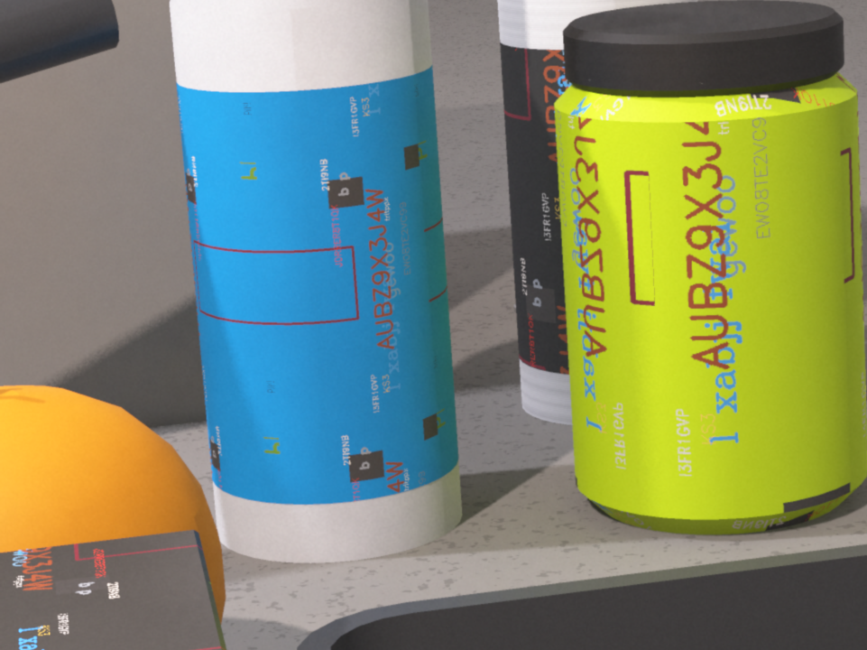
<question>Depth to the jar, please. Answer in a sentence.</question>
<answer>The distance between the lens and the jar is 59.2 centimeters.</answer>
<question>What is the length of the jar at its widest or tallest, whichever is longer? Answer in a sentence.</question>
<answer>The true length of the jar, not its pixel size, is 13.5 centimeters.</answer>
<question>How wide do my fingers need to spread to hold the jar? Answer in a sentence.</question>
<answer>The jar has a width of 7.3 centimeters.</answer>
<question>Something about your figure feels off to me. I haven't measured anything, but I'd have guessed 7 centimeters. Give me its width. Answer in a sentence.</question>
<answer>For the jar, the width is 7.3 centimeters.</answer>
